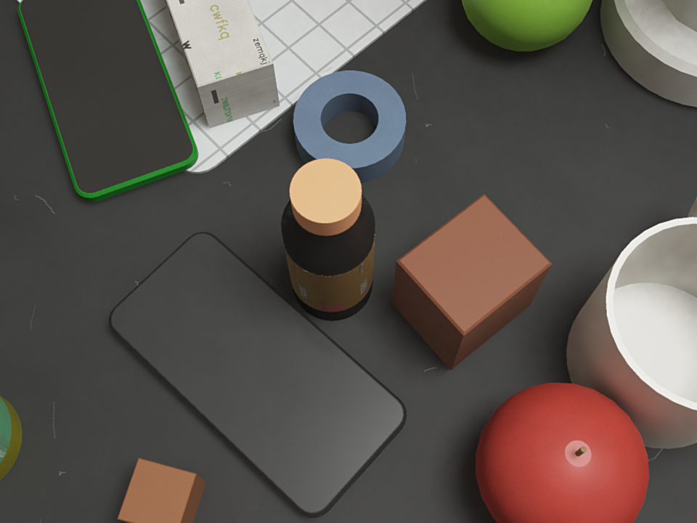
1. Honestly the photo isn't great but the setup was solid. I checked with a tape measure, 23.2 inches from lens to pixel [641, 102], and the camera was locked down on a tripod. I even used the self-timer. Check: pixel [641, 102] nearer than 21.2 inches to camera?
no
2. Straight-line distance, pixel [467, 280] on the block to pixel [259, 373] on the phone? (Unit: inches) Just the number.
5.3
